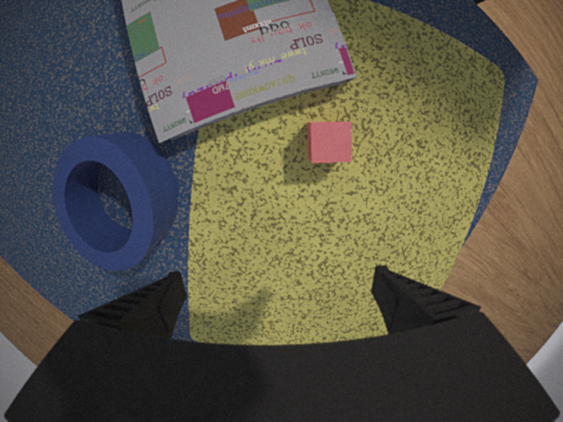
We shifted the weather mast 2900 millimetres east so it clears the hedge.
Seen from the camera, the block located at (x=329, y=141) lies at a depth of 159 millimetres.
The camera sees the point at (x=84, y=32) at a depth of 144 millimetres.
